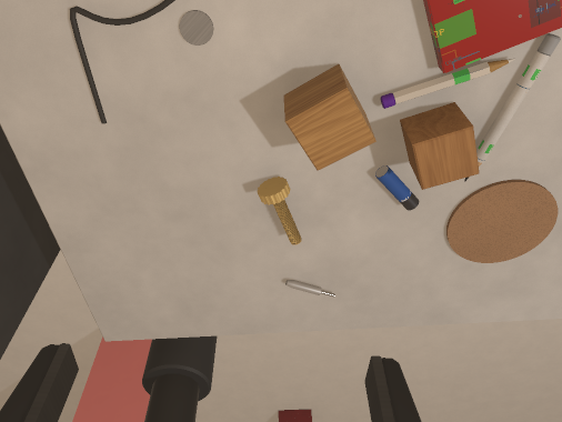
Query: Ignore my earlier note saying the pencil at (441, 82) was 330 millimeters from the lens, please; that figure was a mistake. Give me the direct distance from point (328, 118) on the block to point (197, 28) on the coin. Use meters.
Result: Roughly 0.119 metres.
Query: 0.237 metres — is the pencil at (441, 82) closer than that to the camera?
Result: No.
